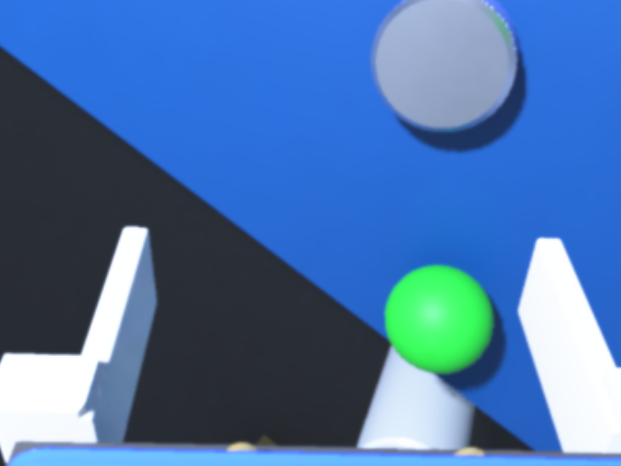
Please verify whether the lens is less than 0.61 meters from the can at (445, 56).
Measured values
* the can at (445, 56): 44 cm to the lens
yes
